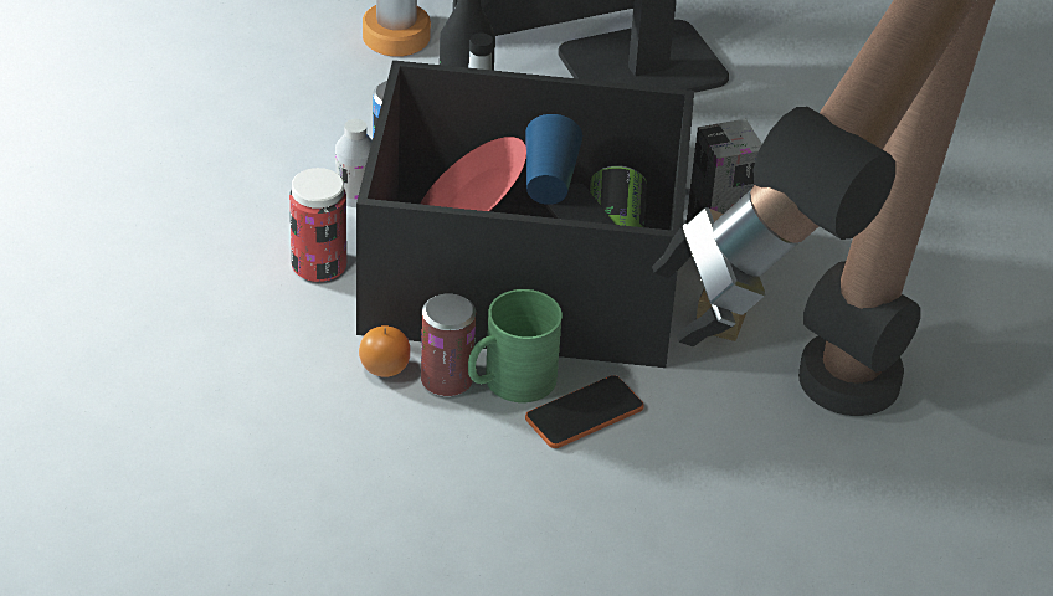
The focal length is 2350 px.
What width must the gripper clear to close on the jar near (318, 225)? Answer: Approximately 0.07 m
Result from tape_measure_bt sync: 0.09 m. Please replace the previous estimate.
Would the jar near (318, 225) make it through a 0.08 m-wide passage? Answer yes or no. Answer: No
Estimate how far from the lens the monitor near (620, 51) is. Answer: Approximately 4.47 m
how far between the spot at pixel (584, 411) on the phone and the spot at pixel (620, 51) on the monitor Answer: Approximately 0.98 m
